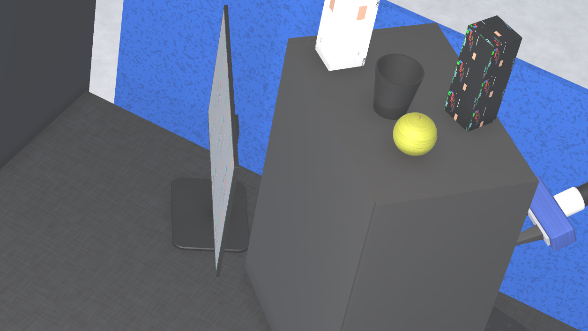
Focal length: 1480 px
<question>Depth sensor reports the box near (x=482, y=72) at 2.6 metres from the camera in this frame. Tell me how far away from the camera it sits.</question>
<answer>2.6 metres</answer>
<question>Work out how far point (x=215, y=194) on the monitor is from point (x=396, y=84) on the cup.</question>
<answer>~0.7 metres</answer>
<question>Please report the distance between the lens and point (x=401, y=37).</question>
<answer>~2.87 metres</answer>
